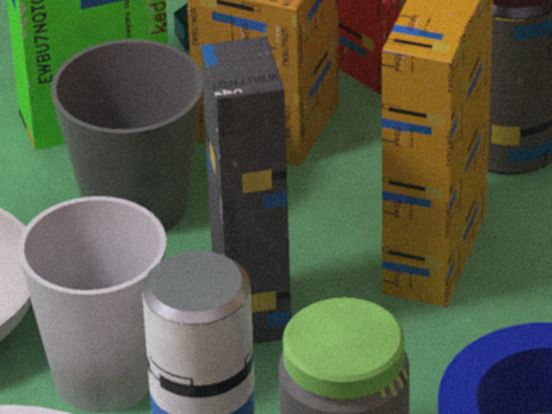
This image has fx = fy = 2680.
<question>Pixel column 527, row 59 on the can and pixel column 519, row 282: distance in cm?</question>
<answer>13 centimetres</answer>
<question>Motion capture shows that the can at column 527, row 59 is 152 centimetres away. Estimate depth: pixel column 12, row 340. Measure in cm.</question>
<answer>148 centimetres</answer>
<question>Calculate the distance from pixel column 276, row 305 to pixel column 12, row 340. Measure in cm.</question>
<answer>15 centimetres</answer>
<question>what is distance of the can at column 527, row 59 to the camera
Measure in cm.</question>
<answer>152 centimetres</answer>
